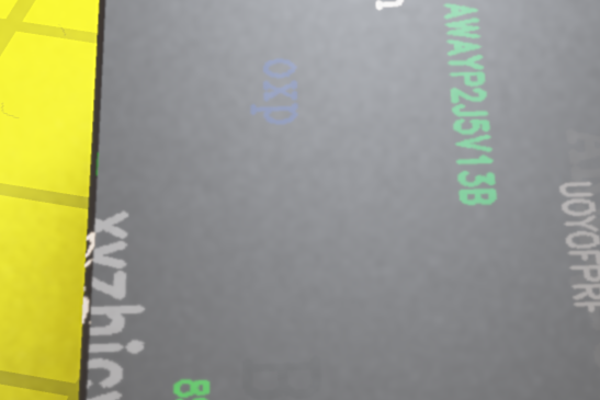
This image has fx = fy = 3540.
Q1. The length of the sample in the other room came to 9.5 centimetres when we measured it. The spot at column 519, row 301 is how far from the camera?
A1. 30.7 centimetres

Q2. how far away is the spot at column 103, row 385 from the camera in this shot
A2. 30 centimetres

